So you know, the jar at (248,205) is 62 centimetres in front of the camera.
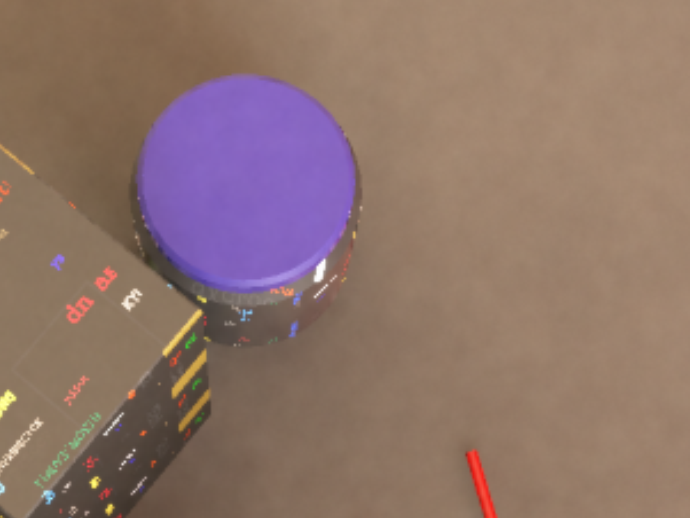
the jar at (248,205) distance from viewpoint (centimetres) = 62
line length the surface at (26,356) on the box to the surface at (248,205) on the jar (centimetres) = 10.7
